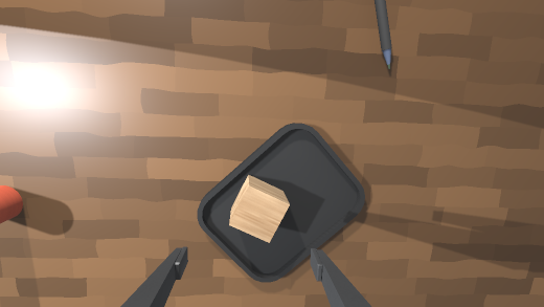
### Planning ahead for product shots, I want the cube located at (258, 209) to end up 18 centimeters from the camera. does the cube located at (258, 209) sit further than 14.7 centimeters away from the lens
Yes.

